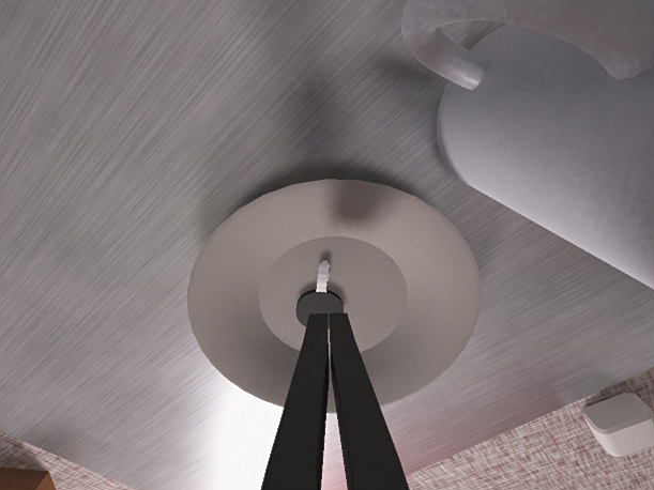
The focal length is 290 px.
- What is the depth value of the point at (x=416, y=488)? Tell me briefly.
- 27.7 cm from the camera.
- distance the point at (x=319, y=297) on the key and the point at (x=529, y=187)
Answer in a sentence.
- The distance is about 11.4 cm.
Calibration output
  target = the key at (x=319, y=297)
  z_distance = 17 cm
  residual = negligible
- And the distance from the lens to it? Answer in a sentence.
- It's 17 cm, as stated.
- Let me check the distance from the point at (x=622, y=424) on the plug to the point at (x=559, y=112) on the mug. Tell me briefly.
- 26.8 cm
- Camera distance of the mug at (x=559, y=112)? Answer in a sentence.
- The camera is 6.7 cm from the mug at (x=559, y=112).
